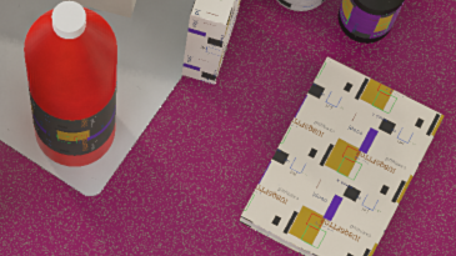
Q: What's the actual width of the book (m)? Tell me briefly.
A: The width across the book works out to 0.14 metres.
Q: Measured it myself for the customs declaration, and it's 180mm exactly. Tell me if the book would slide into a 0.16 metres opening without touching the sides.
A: no
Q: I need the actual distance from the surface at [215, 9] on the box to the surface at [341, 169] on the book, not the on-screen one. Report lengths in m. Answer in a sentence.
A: The vector from the surface at [215, 9] on the box to the surface at [341, 169] on the book has a length of 0.31 metres.
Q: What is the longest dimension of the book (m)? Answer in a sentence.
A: The true length of the book, not its pixel size, is 0.27 metres.
